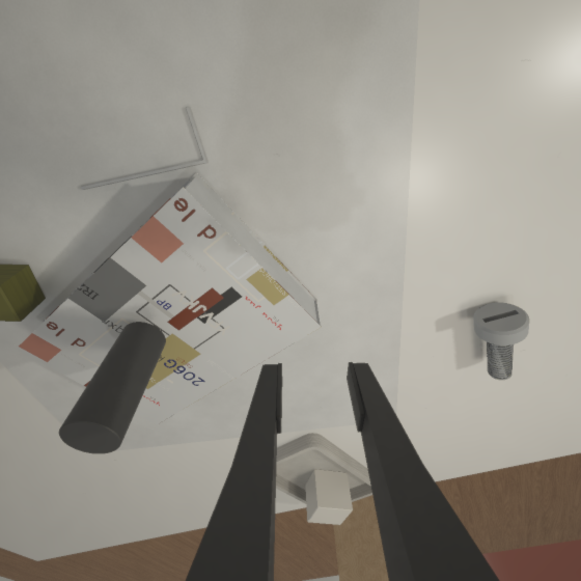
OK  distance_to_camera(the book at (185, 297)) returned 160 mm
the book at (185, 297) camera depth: 160 mm
